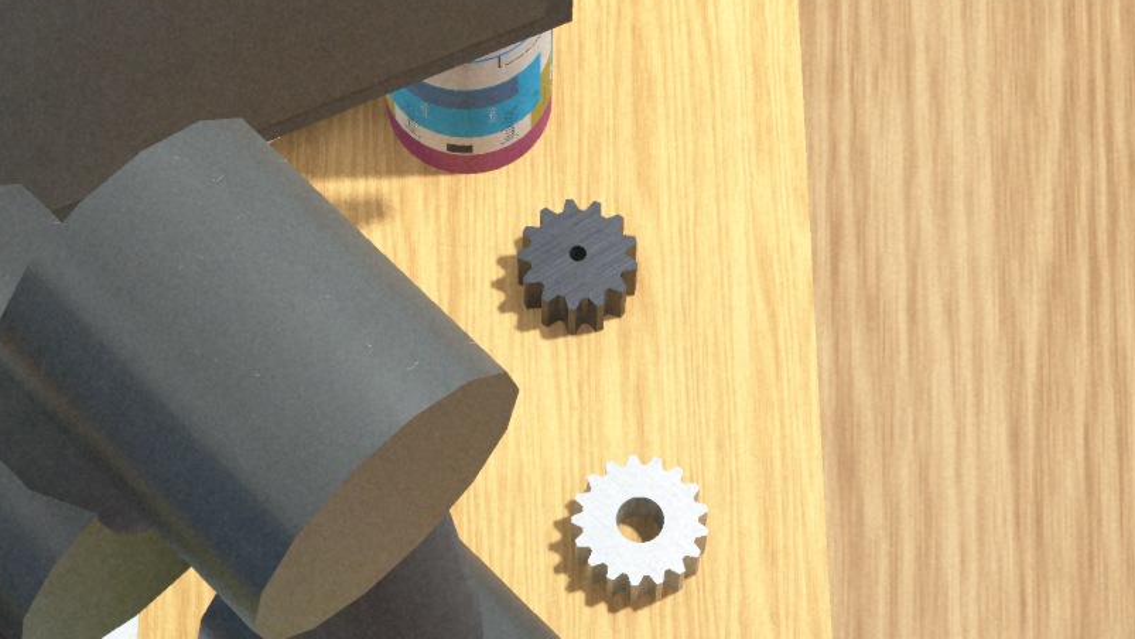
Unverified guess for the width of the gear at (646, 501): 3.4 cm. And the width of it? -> 4.2 cm
